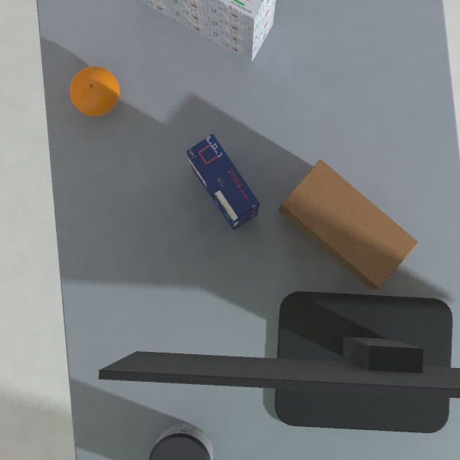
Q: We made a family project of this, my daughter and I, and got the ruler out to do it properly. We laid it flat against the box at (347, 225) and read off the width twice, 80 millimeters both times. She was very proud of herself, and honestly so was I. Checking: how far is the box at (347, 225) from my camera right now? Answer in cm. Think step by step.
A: Physical size = 8.0 cm, as given
Endpoints: (326, 250), (369, 200)
Size in the image = sqrt((369 - 326)^2 + (250 - 200)^2) = 66 px
Focal length: about 1080 px
Distance from the camera = focal length * physical size / size in the image = 1080 * 8.0 / 66 = 130.9 cm
